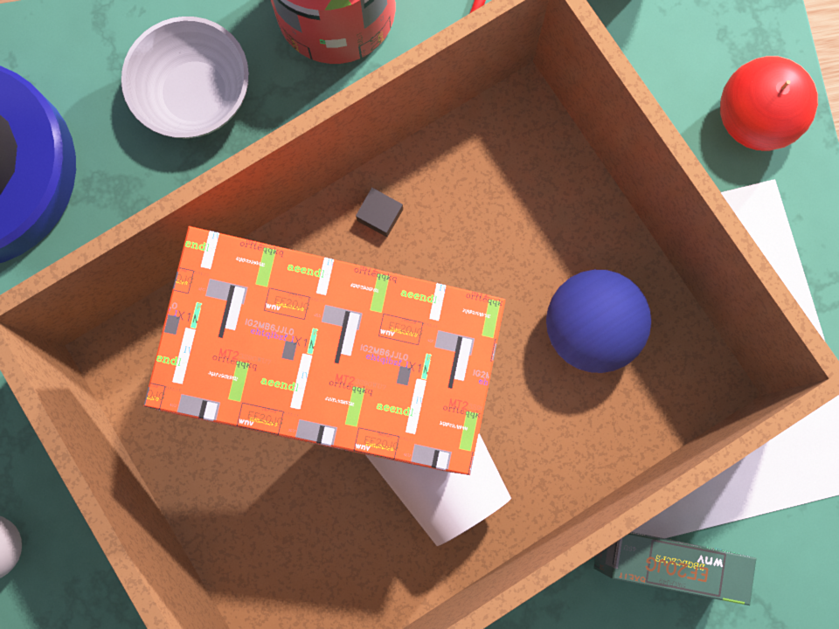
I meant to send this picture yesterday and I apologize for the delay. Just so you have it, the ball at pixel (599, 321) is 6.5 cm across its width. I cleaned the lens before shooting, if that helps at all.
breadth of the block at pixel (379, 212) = 2.6 cm
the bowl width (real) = 8.5 cm
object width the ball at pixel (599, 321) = 6.5 cm
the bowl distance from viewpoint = 72.7 cm
